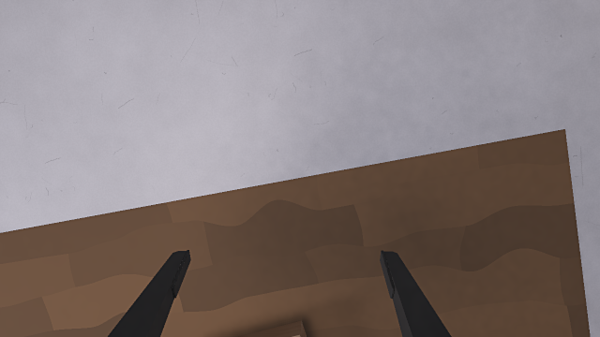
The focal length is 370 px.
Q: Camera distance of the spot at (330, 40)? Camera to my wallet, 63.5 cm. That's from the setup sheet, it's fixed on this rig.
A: Measured from the camera, the spot at (330, 40) is 20.3 cm away.
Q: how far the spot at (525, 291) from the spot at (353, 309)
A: Between the spot at (525, 291) and the spot at (353, 309), the distance is 9.8 cm.
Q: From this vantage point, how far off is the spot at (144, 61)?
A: The z-distance from the camera to the spot at (144, 61) is 21.1 cm.
